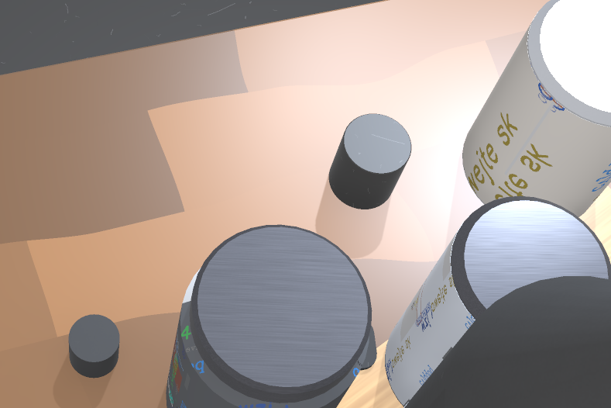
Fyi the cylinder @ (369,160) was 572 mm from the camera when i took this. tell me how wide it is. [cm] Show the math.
Depth = 57.2 cm, as given
Edges: (339, 146), (399, 176)
Size in pixels = sqrt((399 - 339)**2 + (176 - 146)**2) = 67 px
Focal length ~ 1170 px
Actual size = depth * size in pixels / focal length = 57.2 * 67 / 1170 = 3.3 cm
